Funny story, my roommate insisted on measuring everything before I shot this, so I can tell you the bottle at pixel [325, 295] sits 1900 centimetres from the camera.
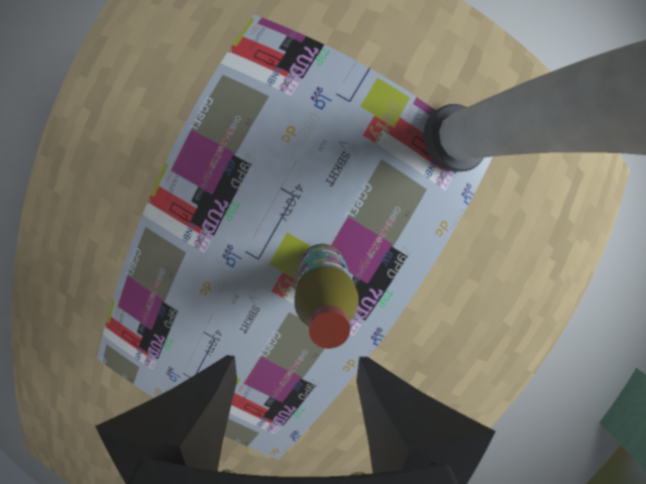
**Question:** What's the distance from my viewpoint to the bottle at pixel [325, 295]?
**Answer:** It looks closer to 23.6 centimetres, so I'd double-check that 1900 centimetres.

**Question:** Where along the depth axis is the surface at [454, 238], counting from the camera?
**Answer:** I'd estimate 39.3 centimetres.

